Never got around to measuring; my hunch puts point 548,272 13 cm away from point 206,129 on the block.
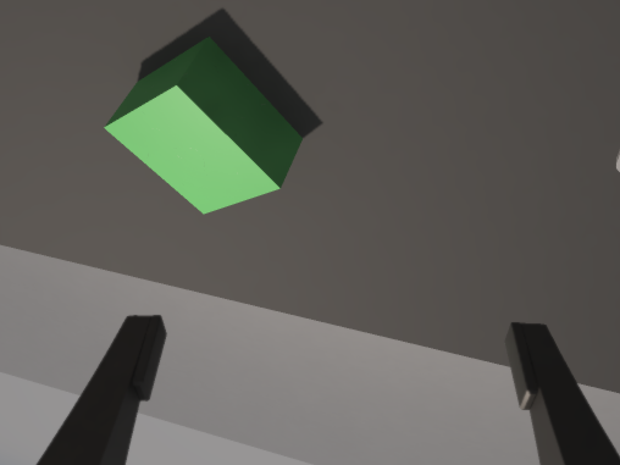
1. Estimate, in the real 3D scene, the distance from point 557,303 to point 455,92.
17.3 cm
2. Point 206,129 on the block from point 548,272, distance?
21.2 cm
